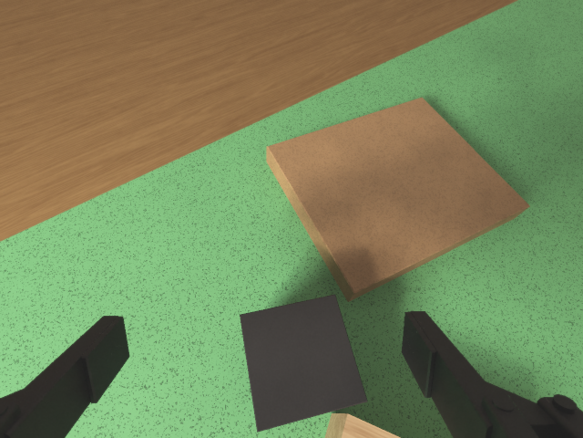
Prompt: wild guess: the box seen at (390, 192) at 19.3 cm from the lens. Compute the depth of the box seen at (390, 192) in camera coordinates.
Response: 24.6 cm

